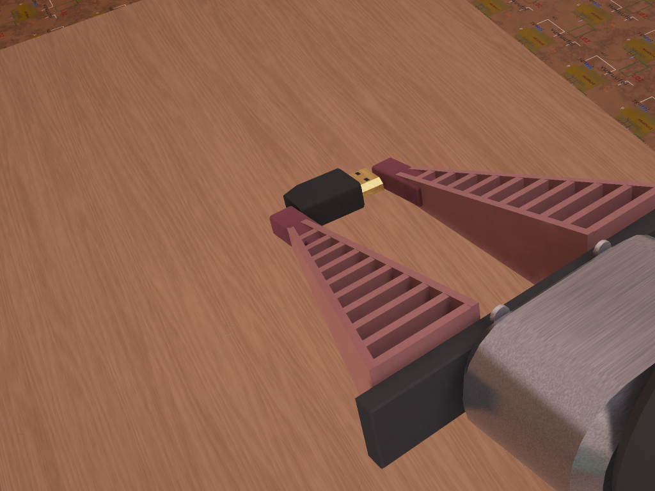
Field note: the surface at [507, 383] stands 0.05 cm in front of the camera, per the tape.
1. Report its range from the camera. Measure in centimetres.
That 0.05 cm doesn't fit this picture. I'd estimate 14.5 cm.
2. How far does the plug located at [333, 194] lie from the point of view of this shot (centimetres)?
23.8 cm.
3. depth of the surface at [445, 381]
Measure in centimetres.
15.8 cm.
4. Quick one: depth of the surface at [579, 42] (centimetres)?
199.3 cm.
